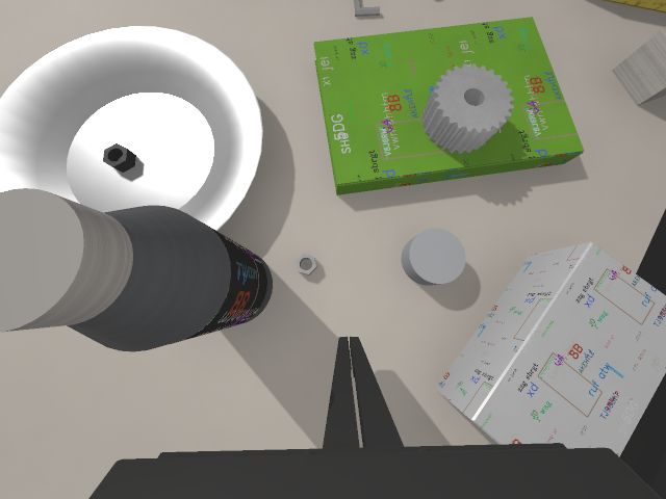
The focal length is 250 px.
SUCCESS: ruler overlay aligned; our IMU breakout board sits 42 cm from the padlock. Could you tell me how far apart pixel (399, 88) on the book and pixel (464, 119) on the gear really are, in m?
About 0.059 m, straight-line.

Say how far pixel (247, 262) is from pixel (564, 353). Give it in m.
I'd say 0.163 m.

